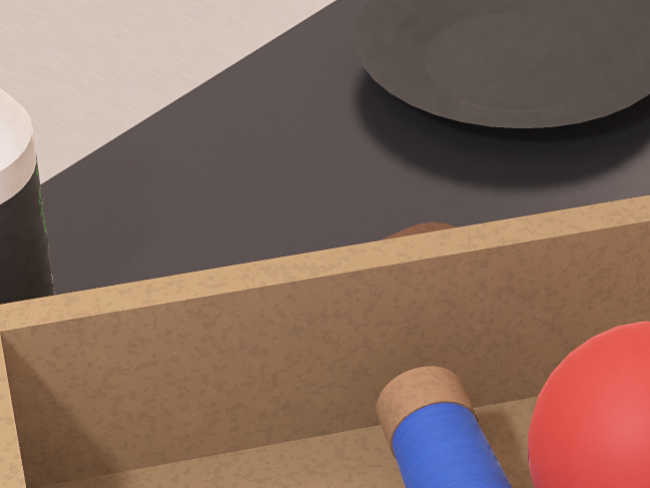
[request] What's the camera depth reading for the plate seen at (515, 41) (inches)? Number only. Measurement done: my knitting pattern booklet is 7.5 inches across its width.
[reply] 32.8
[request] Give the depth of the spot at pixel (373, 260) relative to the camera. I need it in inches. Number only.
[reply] 23.6
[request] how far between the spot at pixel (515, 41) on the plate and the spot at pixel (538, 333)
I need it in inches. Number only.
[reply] 9.2
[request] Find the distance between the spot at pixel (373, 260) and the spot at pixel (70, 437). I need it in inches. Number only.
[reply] 4.6
